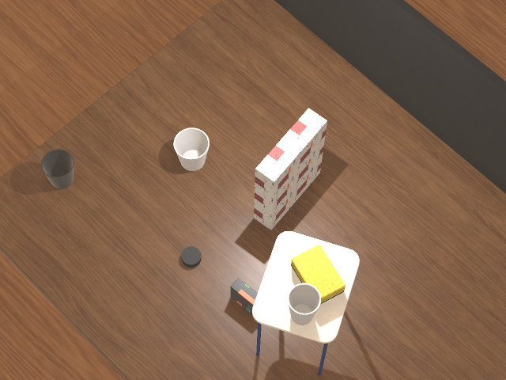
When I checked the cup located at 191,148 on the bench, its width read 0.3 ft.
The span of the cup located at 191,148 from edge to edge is 0.3 ft.
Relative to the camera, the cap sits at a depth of 10.1 ft.
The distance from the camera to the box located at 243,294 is 9.8 ft.
